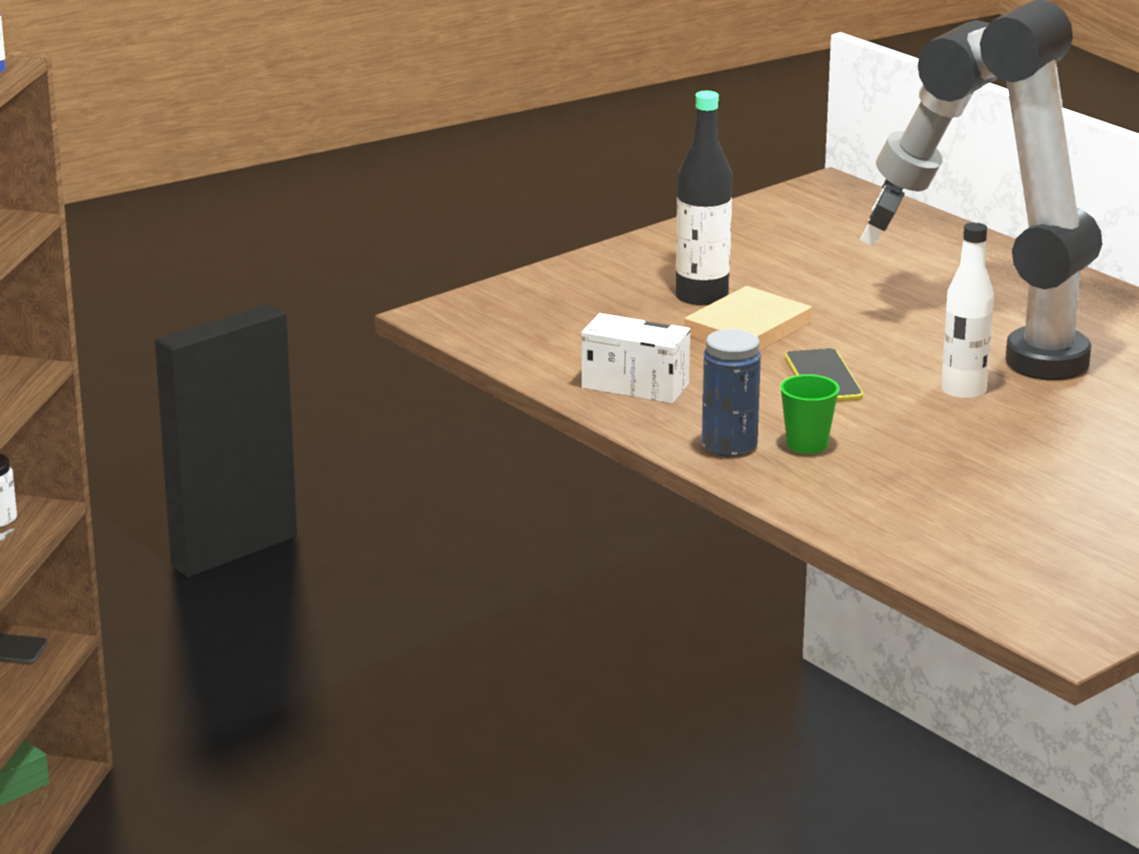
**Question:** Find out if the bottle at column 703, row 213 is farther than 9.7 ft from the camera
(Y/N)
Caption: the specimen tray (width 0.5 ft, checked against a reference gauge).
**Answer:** Y

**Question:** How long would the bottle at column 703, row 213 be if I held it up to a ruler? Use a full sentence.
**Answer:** Along its longest axis, the bottle at column 703, row 213 measures 1 ft.

